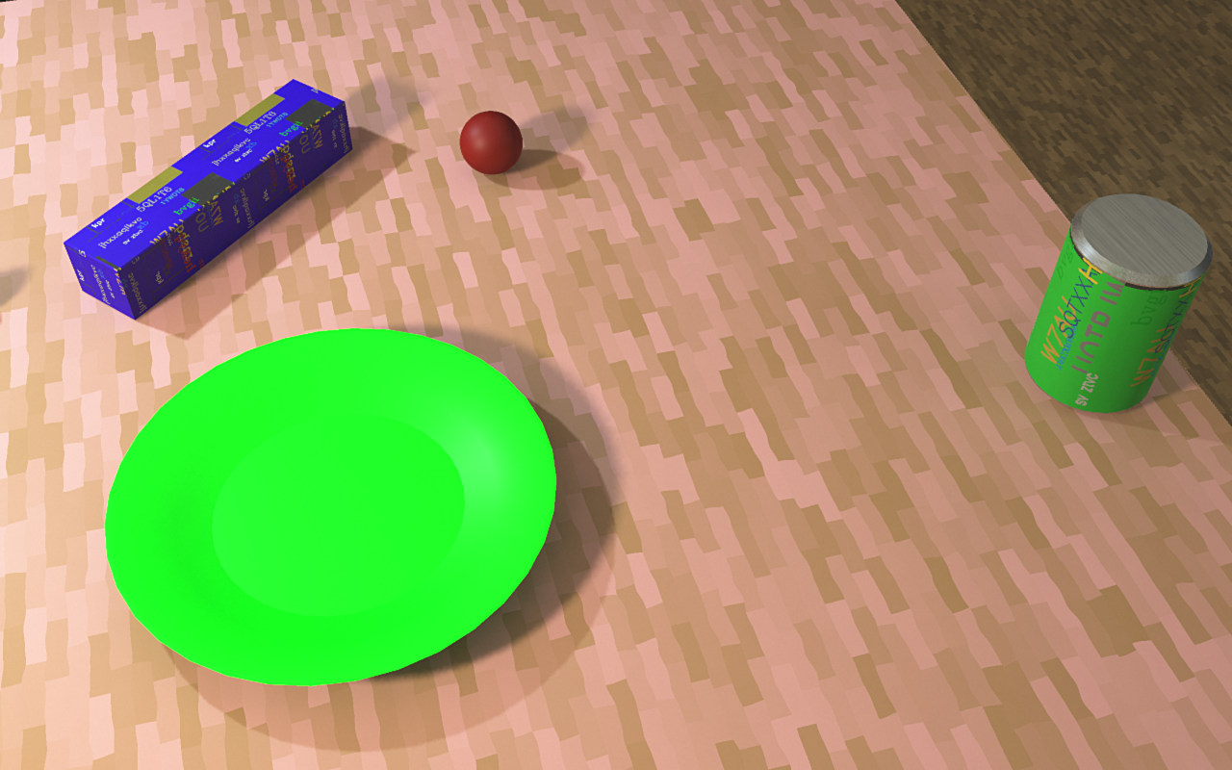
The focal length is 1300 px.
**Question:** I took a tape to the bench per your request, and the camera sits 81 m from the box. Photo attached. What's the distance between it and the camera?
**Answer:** I think there's been a mix-up: it looks like 80.7 cm, not 81 m.

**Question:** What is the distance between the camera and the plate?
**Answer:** 69.8 cm

